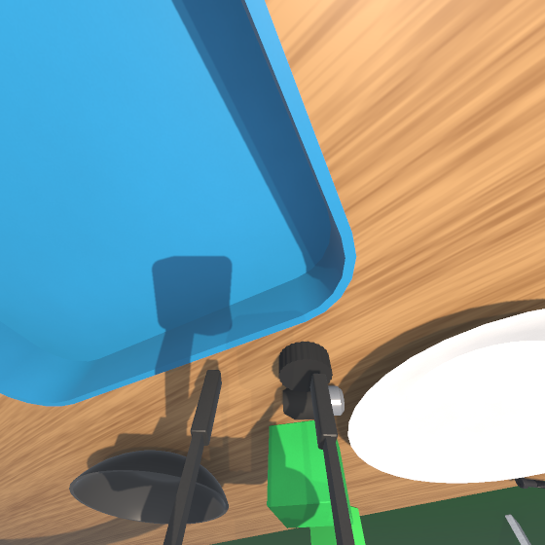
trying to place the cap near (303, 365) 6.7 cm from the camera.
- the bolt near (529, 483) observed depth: 23.9 cm
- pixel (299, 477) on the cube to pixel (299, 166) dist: 19.4 cm
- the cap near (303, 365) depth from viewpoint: 14 cm
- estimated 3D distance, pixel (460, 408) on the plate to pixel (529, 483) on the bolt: 16.9 cm
